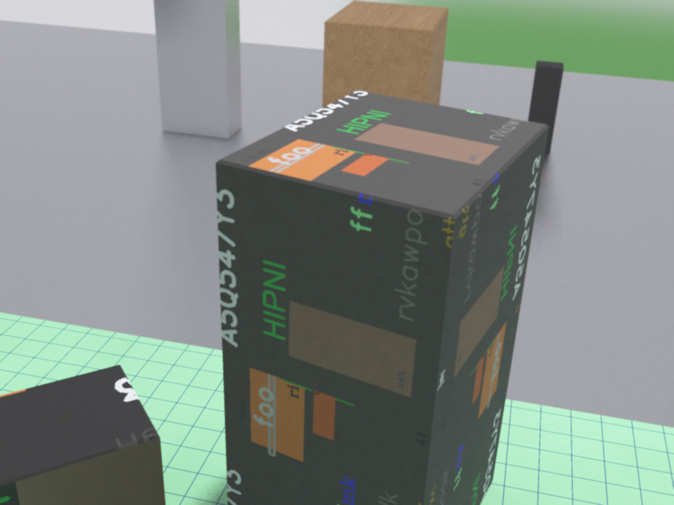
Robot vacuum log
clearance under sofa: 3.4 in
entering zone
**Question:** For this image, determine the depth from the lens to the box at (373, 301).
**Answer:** 7.8 in

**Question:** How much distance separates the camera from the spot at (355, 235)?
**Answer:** 7.6 in

